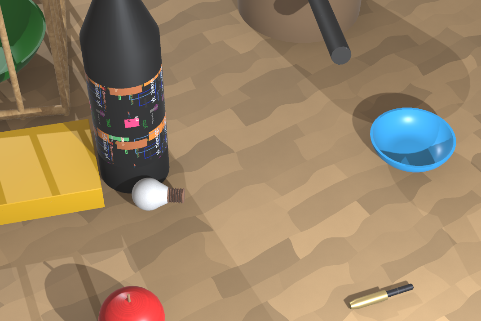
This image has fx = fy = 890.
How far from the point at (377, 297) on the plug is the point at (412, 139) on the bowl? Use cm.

Around 23.5 centimeters

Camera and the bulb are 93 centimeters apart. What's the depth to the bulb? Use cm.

93 centimeters

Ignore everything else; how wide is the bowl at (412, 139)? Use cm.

Around 9.5 centimeters

